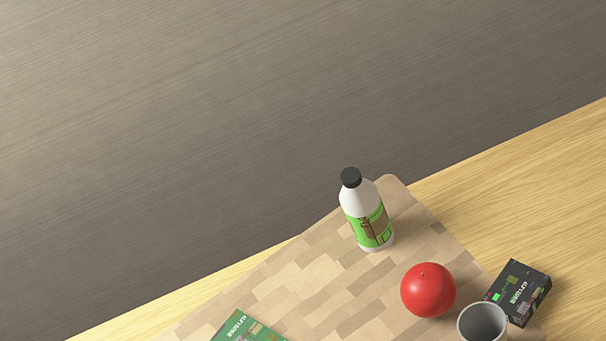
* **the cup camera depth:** 1.77 m.
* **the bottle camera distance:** 1.81 m.
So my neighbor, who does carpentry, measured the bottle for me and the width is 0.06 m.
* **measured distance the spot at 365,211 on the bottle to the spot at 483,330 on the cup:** 0.26 m.
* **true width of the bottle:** 0.06 m.
